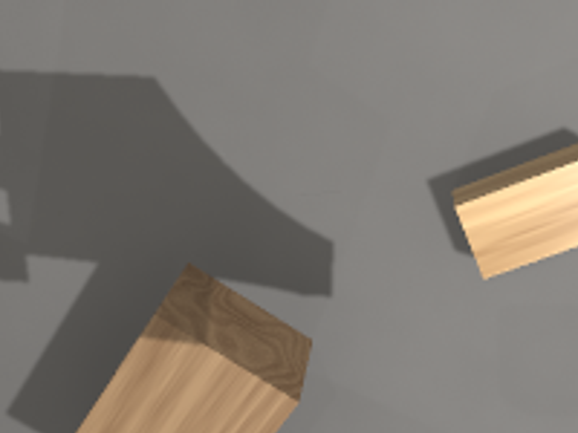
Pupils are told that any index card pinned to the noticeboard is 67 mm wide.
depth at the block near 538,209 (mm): 217
